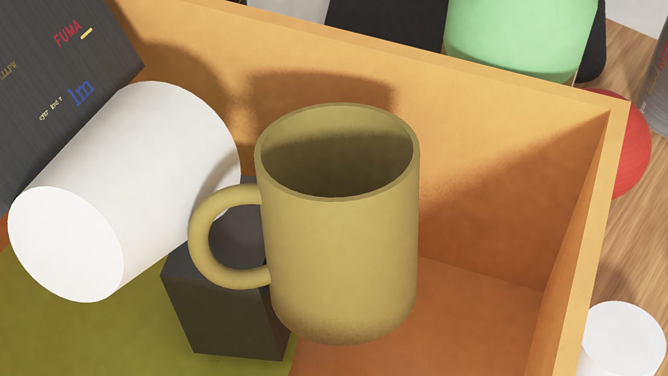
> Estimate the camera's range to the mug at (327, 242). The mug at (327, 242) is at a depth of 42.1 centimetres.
42.1 centimetres
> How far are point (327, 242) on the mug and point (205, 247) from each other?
Approx. 6.5 centimetres
